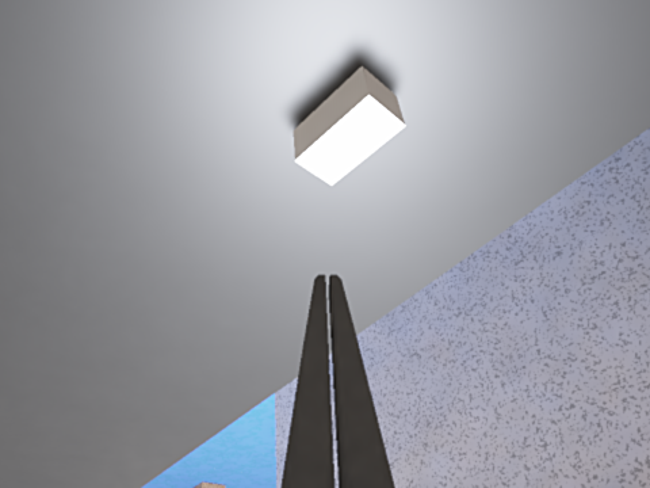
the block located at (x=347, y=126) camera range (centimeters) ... 19.3
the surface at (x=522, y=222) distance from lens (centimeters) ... 70.3
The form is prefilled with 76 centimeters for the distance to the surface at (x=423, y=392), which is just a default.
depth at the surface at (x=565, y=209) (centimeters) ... 65.6
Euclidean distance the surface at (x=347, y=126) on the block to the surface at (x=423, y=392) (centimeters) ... 61.8
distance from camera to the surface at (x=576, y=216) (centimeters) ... 64.1
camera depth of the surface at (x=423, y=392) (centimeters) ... 74.1
